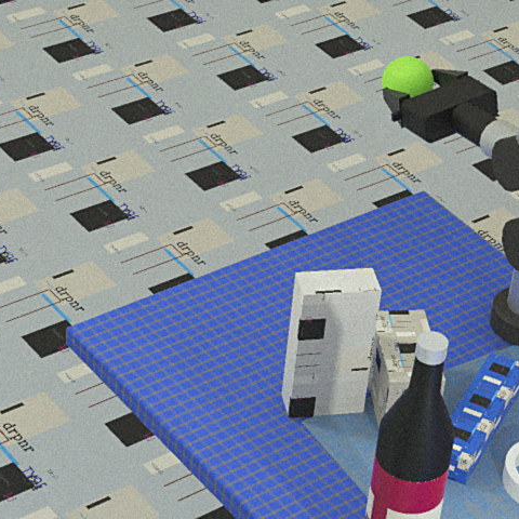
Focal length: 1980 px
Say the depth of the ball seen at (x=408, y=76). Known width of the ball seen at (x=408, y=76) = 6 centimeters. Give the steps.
Physical size = 6.0 cm (as stated)
Opposite edges: (386, 68), (433, 85)
Apparent size = √((433 − 386)² + (85 − 68)²) = 50 px
Depth = focal length × physical size ÷ apparent size = 1980 × 6.0 ÷ 50 = 237.6 cm
